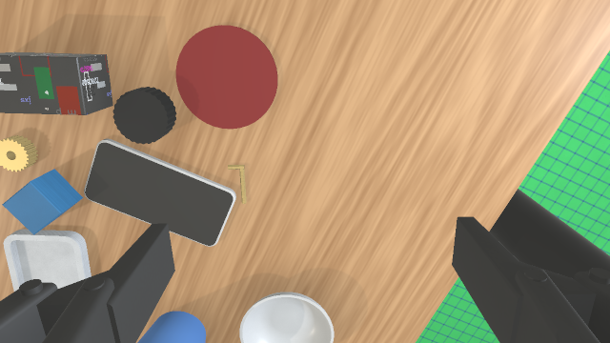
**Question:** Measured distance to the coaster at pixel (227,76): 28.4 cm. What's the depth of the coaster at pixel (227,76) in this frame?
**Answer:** 28.4 cm.

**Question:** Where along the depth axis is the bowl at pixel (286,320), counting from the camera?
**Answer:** Approximately 34.9 cm.

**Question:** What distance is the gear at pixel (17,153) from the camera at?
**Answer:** Approximately 29.6 cm.

